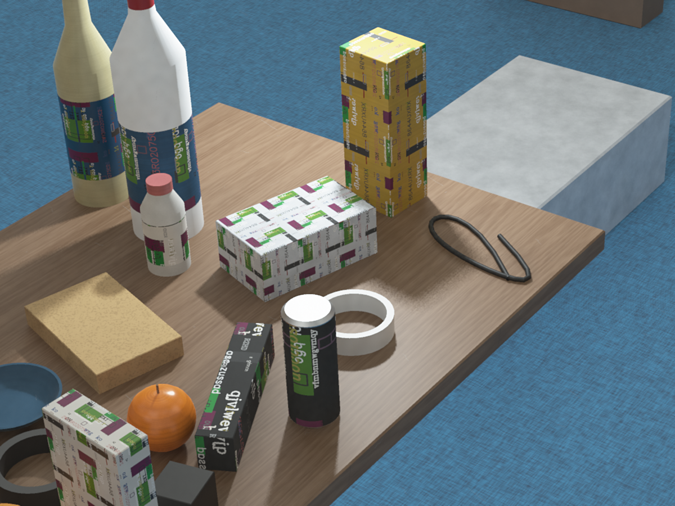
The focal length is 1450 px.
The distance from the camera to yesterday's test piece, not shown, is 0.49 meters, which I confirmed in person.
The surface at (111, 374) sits 1.52 meters from the camera.
